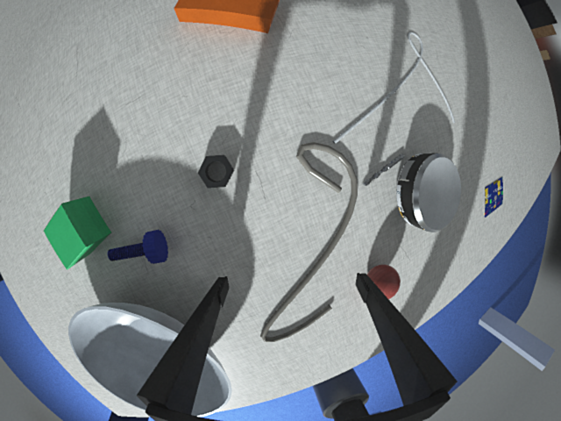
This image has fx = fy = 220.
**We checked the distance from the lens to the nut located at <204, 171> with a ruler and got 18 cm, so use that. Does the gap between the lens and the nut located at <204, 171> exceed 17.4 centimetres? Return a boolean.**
True

